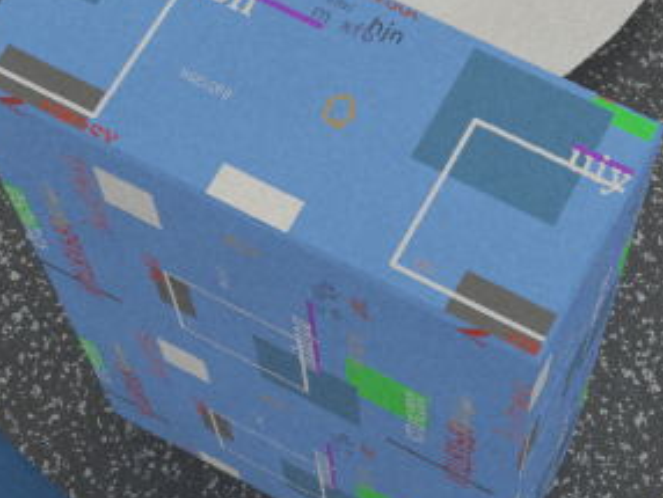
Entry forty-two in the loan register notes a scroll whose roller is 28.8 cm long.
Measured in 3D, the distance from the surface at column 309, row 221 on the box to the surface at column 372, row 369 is 3.9 cm.
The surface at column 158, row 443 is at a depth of 40 cm.
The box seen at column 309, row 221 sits 24.3 cm from the camera.
